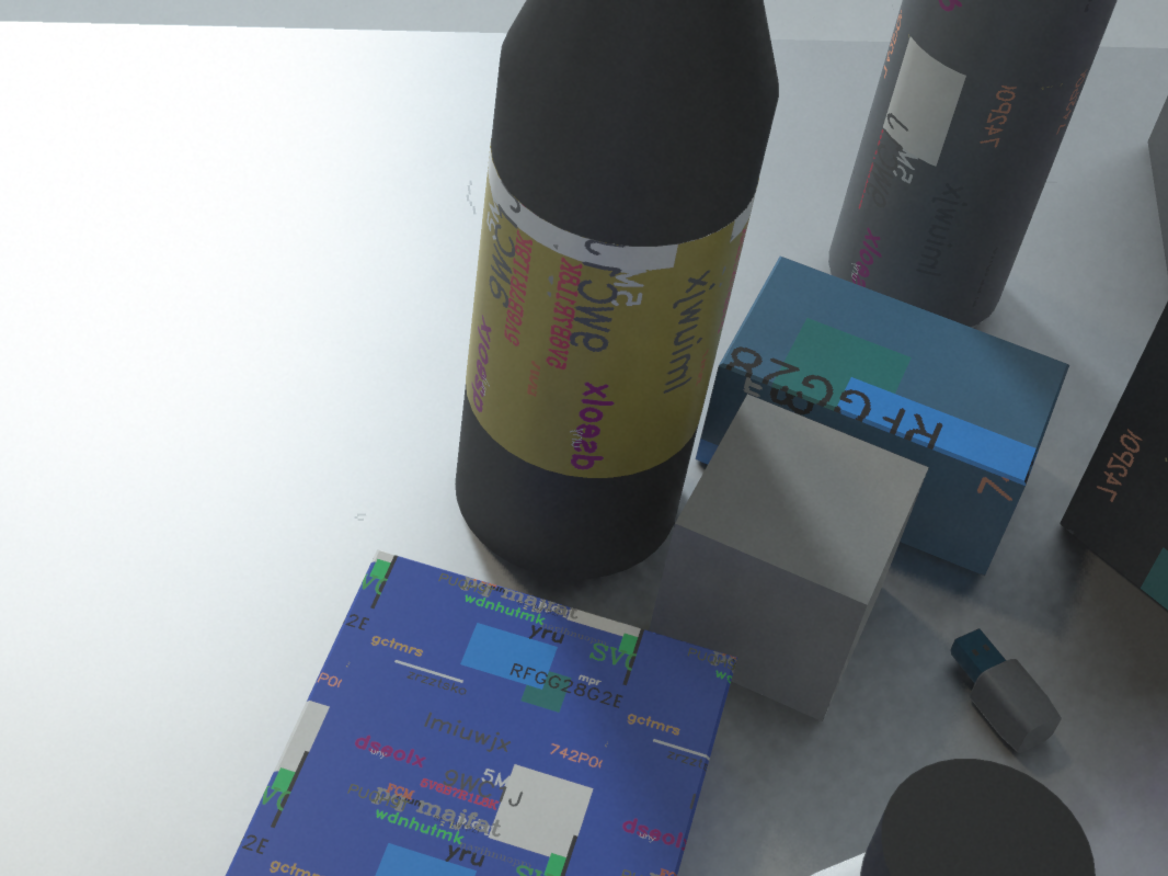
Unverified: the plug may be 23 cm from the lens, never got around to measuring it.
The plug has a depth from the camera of 45.5 cm.
